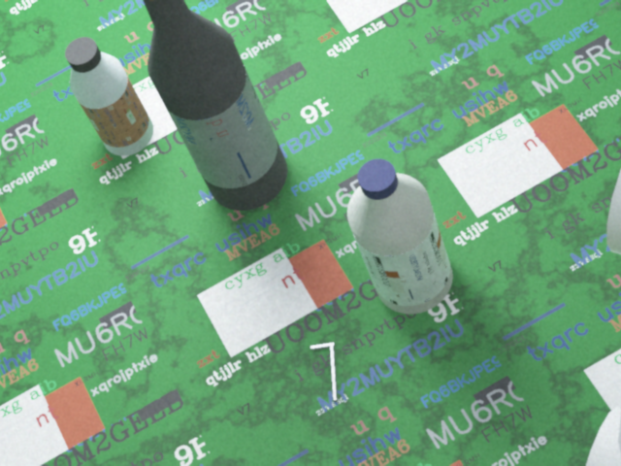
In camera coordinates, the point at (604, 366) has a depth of 4.5 feet.
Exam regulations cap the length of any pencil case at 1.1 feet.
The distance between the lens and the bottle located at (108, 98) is 4.9 feet.
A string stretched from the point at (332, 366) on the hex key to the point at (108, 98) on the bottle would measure 1.1 feet.
